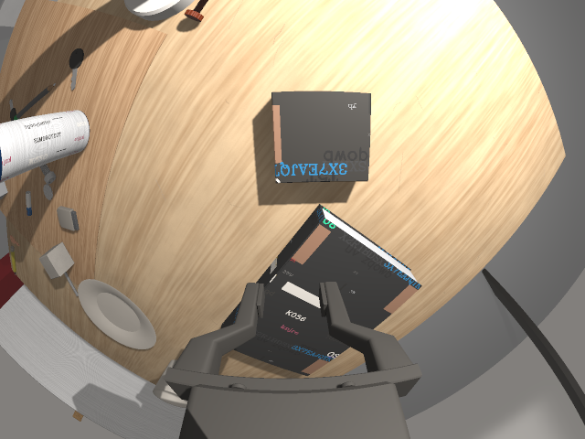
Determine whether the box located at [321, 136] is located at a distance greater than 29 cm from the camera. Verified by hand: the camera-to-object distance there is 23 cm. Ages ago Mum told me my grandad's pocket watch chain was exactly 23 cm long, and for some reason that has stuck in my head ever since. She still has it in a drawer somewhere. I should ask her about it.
No.

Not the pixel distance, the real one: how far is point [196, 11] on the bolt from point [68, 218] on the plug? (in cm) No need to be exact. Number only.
38

